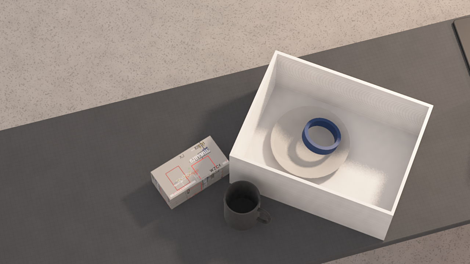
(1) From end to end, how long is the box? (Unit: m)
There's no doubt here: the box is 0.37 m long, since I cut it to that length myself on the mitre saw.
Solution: 0.37 m
